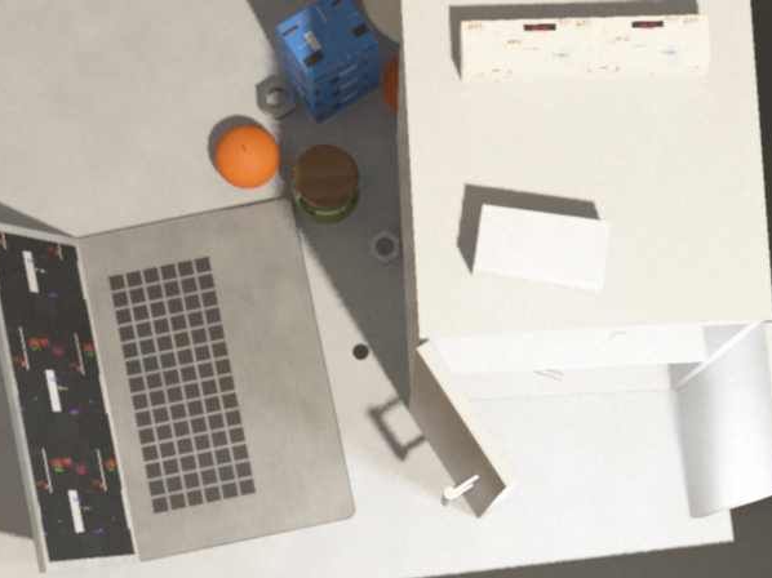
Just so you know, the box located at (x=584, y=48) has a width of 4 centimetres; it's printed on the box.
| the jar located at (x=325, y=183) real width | 6 centimetres |
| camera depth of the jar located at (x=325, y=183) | 200 centimetres |
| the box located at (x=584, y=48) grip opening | 4 centimetres |
